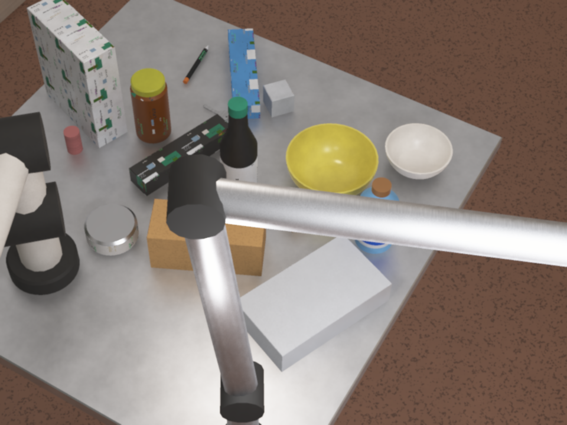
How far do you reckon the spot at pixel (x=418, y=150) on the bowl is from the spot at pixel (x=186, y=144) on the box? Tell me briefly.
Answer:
Approximately 404 mm.
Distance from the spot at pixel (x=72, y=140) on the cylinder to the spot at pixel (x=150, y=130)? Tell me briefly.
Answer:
Around 132 mm.
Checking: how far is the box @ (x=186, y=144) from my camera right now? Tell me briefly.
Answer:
Estimated at 1734 mm.
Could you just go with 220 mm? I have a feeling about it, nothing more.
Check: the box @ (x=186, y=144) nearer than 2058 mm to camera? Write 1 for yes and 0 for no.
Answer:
1
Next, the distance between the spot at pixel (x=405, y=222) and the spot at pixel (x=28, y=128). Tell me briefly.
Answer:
648 mm or so.
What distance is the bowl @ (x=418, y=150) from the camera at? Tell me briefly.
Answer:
1776 mm, roughly.
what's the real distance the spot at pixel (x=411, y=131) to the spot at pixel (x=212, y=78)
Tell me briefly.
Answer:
Approximately 387 mm.
